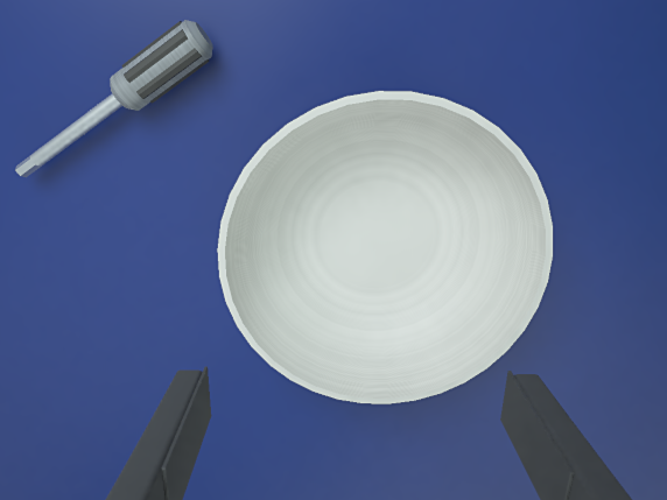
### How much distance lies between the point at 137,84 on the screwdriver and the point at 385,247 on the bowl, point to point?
Looks like 13.4 cm.

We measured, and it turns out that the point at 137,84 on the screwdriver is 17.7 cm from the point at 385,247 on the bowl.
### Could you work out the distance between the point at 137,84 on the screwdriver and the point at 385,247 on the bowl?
You said it's 17.7 cm.

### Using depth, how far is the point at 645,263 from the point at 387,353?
It comes to 18.5 cm.

